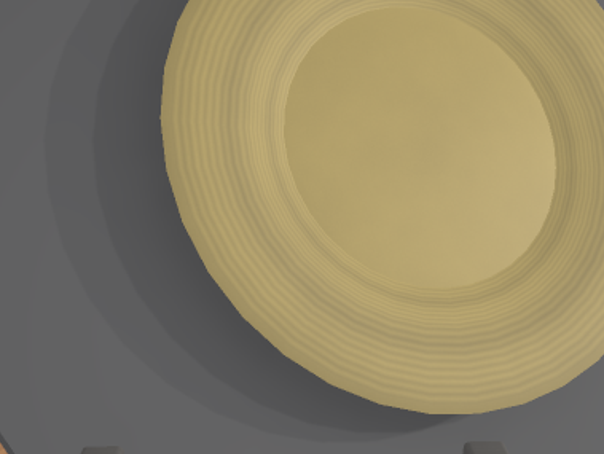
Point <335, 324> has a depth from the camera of 18 centimetres.
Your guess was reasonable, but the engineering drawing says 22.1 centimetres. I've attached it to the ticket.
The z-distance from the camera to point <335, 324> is 22.1 centimetres.
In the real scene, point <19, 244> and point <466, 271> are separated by 18.6 centimetres, point to point.
